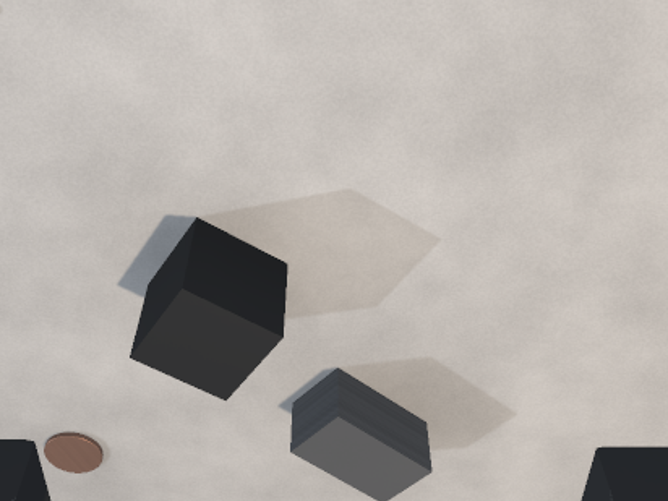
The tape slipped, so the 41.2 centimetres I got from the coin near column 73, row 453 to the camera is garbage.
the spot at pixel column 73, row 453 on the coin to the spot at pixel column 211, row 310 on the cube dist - 11.4 centimetres.
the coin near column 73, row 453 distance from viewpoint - 30.2 centimetres.
